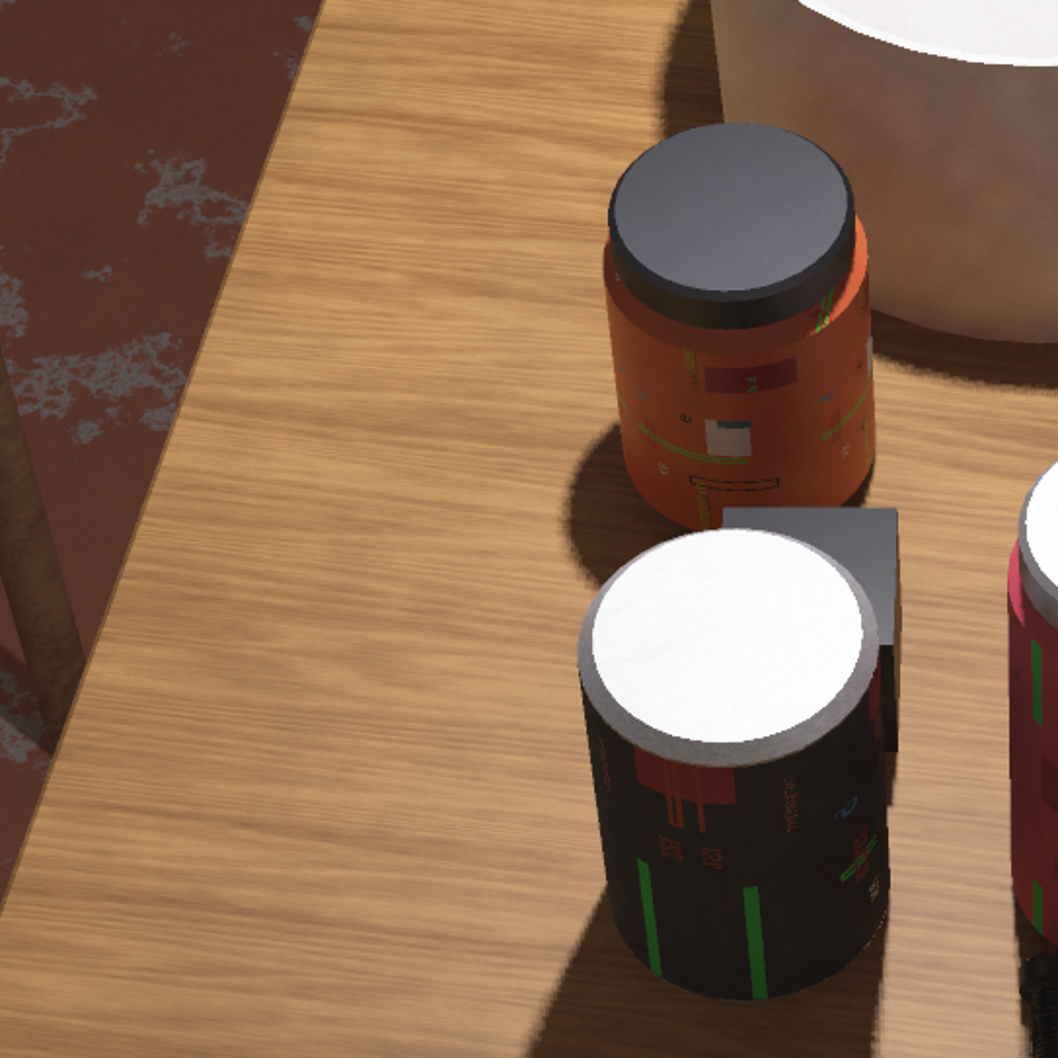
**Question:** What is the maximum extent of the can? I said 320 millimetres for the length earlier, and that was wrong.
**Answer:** The longest visible dimension of the can is 125 millimetres.

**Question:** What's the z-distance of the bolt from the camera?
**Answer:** Seen from the camera, the bolt lies at a depth of 1130 millimetres.

